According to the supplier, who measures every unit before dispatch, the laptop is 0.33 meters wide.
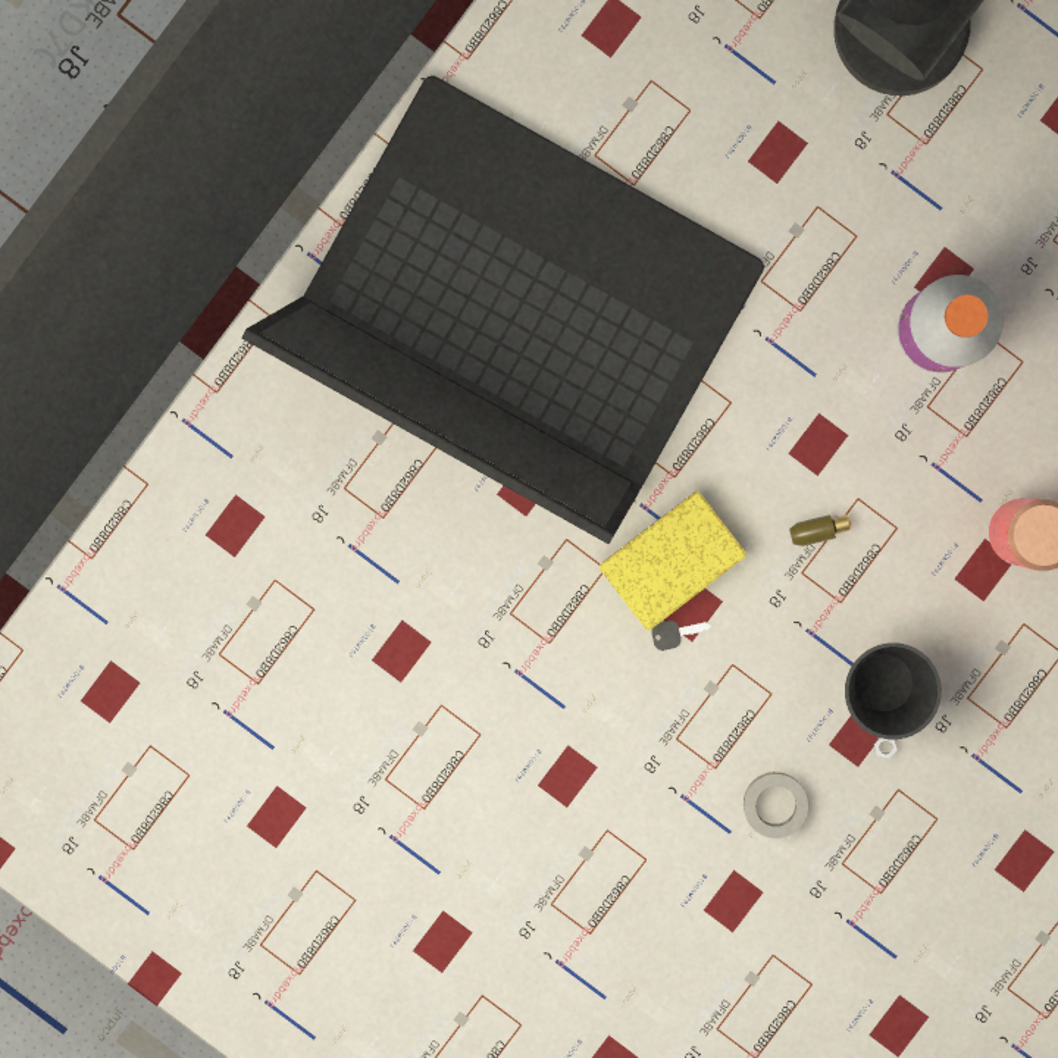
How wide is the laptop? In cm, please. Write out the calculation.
Physical size ≈ 33.0 cm (your figure)
No estimate is needed, so the answer is 33.0 cm.
